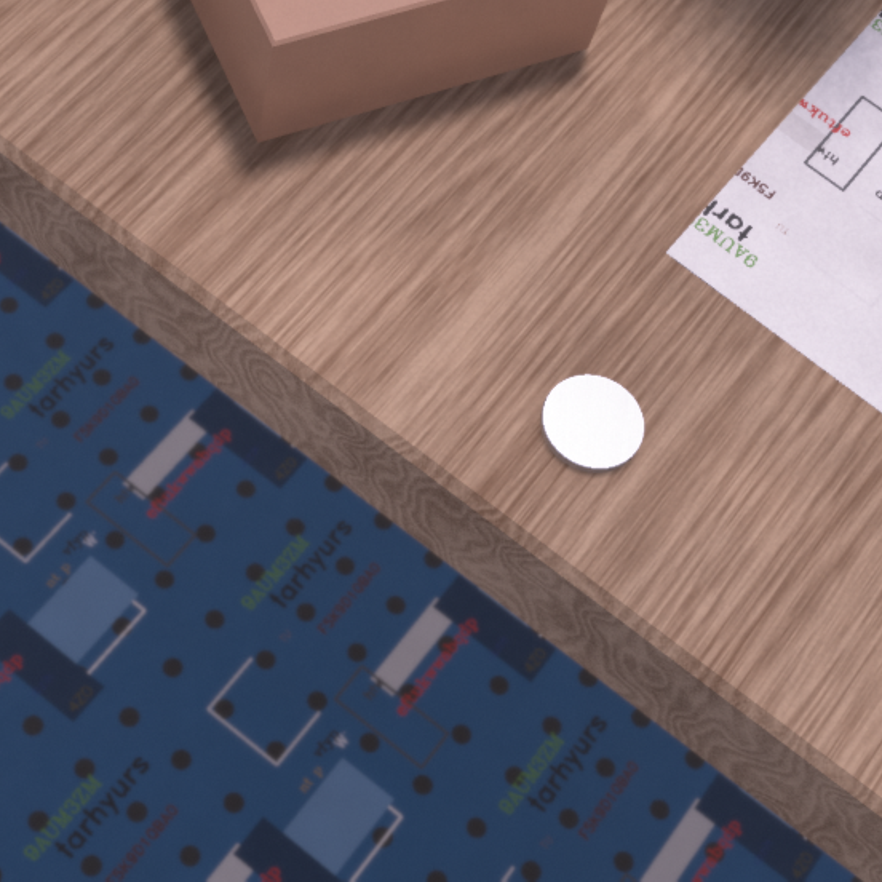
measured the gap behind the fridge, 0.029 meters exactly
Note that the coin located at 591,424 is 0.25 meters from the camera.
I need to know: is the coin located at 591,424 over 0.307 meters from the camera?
No.
